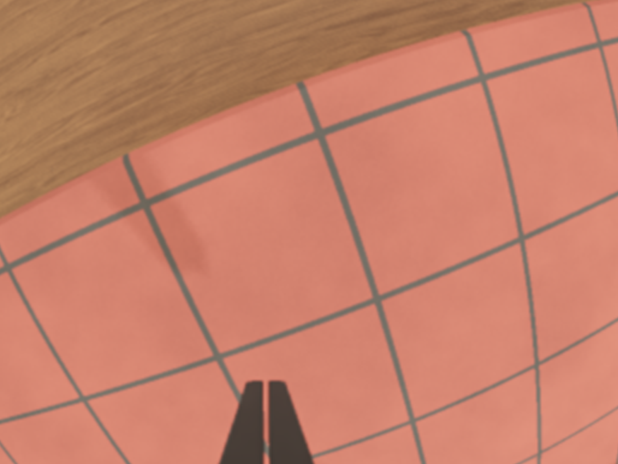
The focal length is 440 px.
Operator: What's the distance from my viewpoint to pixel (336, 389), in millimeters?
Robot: 143
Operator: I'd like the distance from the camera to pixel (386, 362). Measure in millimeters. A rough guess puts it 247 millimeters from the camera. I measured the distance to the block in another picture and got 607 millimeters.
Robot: 142
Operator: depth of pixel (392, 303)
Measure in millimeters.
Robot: 137
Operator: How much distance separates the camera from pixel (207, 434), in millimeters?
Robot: 142
